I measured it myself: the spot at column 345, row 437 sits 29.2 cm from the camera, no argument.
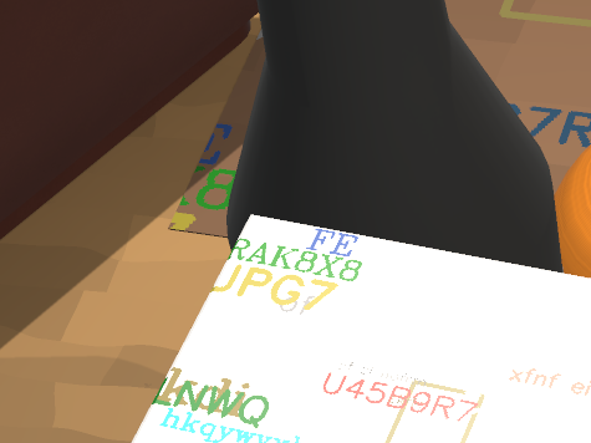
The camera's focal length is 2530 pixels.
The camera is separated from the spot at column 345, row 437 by 29.2 cm.
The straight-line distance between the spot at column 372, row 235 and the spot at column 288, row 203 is 1.4 cm.
